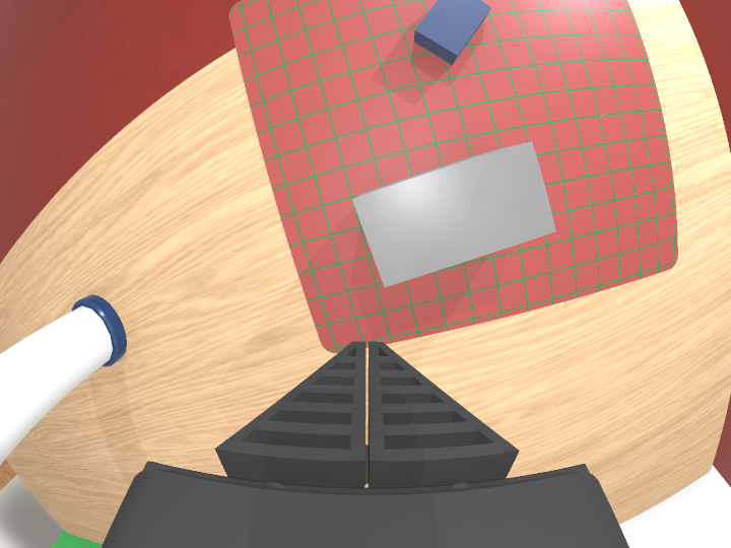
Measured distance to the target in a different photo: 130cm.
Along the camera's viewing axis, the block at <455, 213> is 19.5cm out.
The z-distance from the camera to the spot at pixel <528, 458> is 34.5cm.
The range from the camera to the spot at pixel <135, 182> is 29.9cm.
